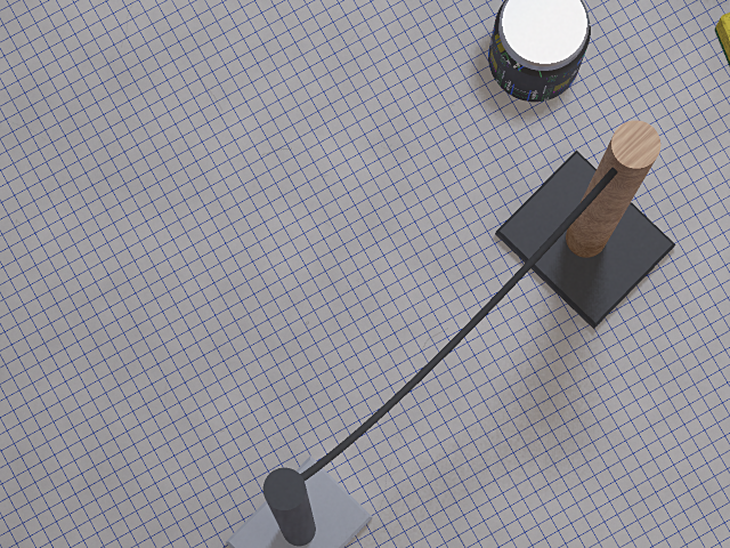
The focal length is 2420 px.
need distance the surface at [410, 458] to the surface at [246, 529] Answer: I'd say 13 centimetres.
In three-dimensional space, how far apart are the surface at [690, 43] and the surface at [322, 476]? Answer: I get 43 centimetres.
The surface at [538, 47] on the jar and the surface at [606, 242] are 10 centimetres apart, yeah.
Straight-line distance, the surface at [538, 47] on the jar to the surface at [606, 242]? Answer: 10 centimetres, as you mentioned.
